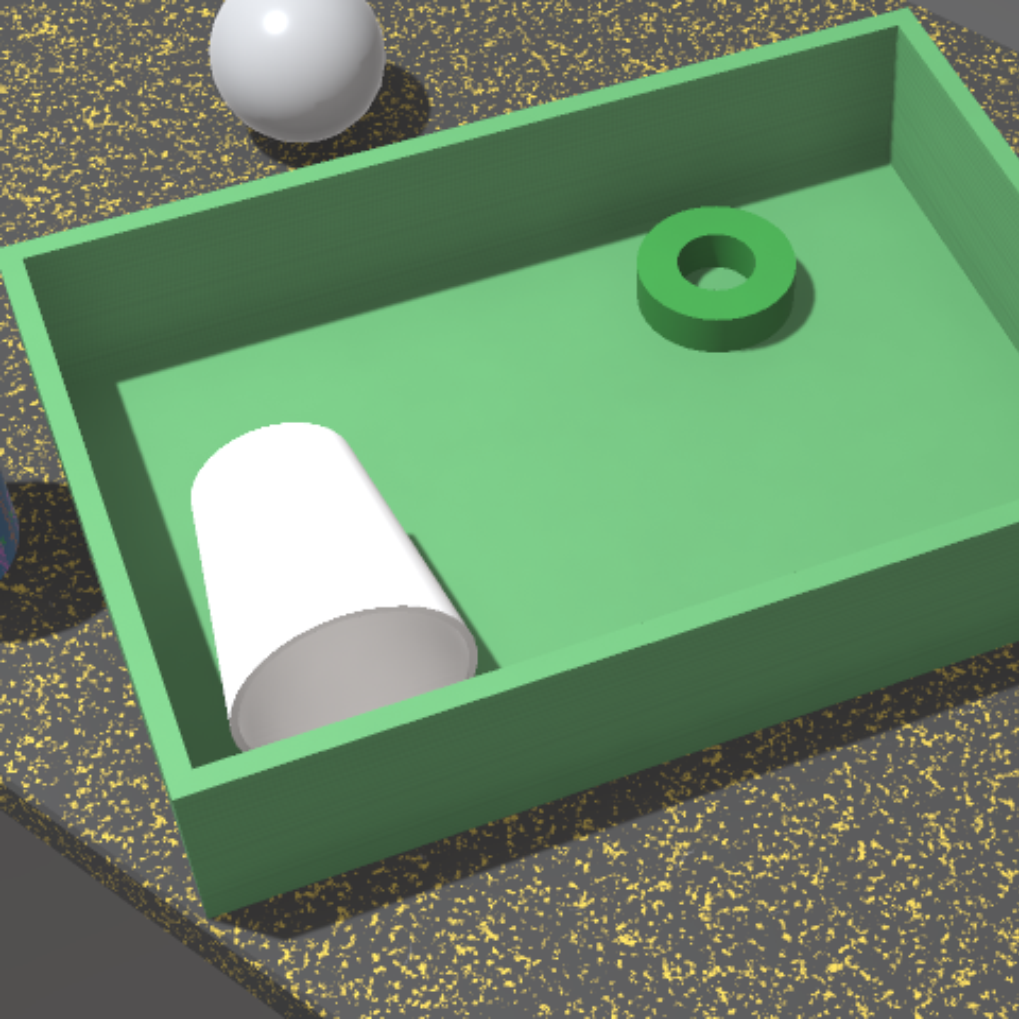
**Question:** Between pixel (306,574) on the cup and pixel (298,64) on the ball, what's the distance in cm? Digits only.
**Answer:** 29

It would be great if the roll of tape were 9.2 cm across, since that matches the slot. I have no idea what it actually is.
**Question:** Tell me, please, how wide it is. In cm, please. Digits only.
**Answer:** 6.3

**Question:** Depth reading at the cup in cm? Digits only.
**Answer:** 77.2

